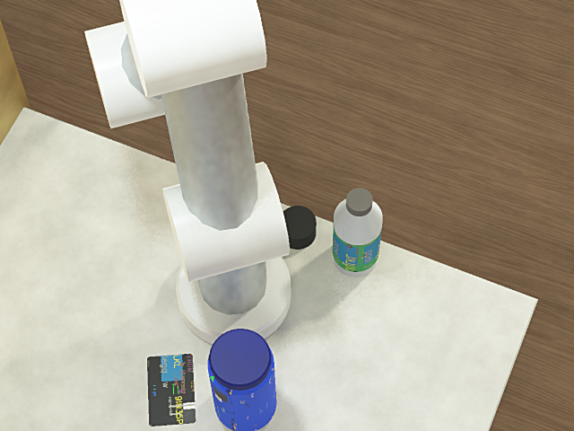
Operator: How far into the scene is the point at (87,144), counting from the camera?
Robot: 5.6 ft.
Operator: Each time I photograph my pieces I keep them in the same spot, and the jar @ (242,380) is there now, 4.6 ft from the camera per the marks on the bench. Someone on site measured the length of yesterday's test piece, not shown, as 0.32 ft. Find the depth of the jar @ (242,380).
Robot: 4.6 ft.
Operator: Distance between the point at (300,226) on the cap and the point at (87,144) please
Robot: 1 ft.
